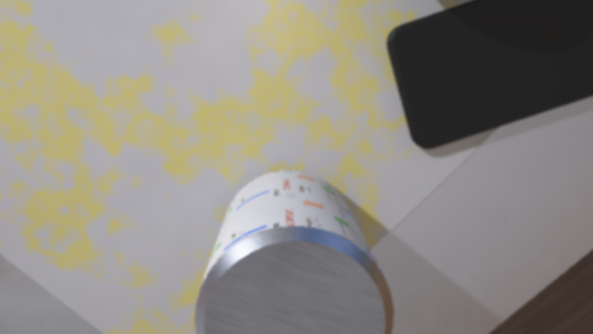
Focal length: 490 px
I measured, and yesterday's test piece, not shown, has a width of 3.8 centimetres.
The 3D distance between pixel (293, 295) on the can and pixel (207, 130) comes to 12.7 centimetres.
